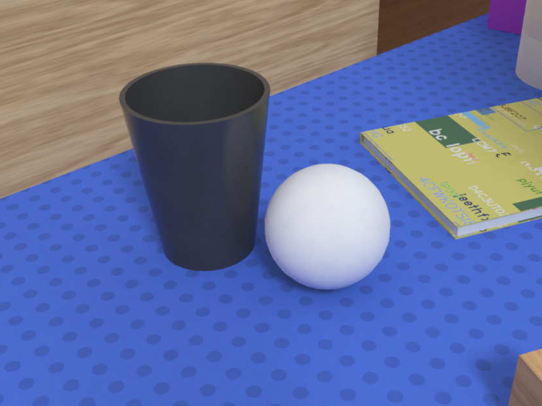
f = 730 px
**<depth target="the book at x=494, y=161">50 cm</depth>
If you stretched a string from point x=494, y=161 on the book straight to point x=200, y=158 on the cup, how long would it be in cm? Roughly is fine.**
23 cm

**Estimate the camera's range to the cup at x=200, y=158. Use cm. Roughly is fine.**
37 cm

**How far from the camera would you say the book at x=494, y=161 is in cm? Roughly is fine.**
50 cm

